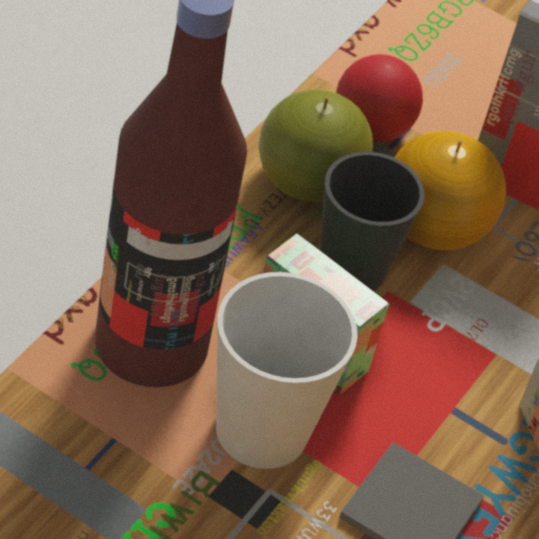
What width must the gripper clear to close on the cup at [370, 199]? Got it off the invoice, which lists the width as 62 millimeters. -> The span of the cup at [370, 199] from edge to edge is 62 millimeters.
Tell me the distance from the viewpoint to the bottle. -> Along the camera's viewing axis, the bottle is 1077 millimeters out.
